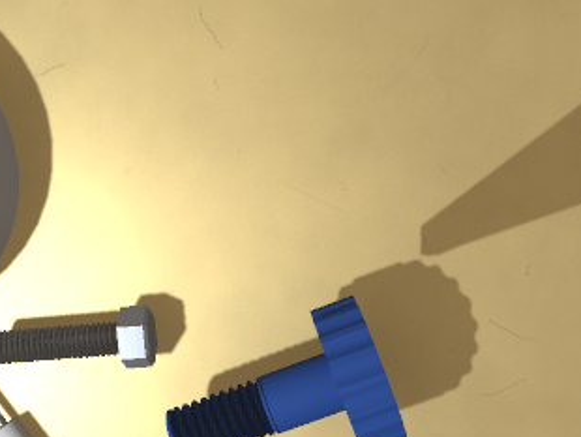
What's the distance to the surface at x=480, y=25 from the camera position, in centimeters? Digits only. 25.9
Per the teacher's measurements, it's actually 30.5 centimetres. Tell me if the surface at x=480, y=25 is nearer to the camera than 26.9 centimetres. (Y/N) N
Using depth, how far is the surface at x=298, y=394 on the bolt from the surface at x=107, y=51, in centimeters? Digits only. 15.5
